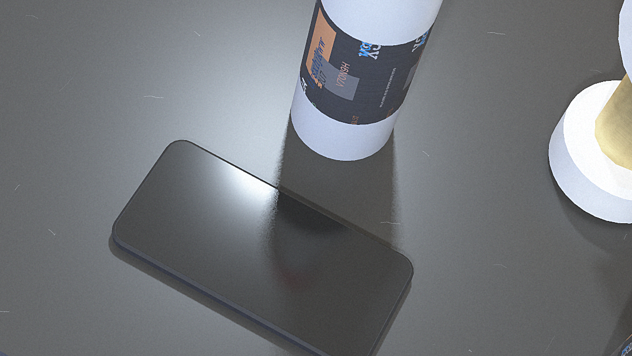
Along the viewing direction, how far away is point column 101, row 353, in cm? 61 centimetres.
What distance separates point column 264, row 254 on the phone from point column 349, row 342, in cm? 6 centimetres.
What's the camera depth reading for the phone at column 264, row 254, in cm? 64 centimetres.
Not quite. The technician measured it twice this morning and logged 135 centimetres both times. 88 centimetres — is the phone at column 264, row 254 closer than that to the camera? No.
